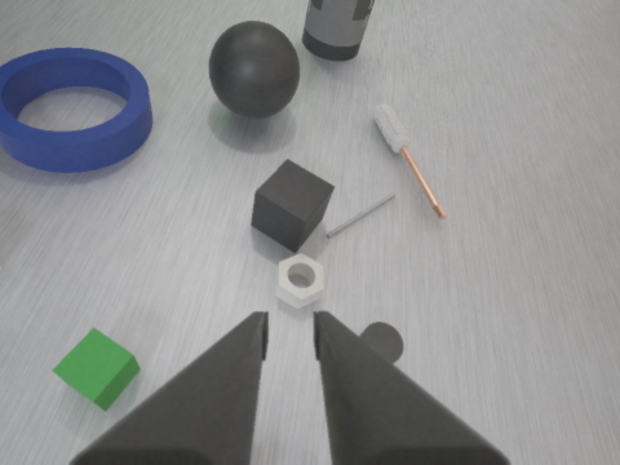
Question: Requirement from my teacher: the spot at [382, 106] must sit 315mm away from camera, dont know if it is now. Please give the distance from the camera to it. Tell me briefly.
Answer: It's about 330mm away.

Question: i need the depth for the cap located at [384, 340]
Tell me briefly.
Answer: Estimated at 212mm.

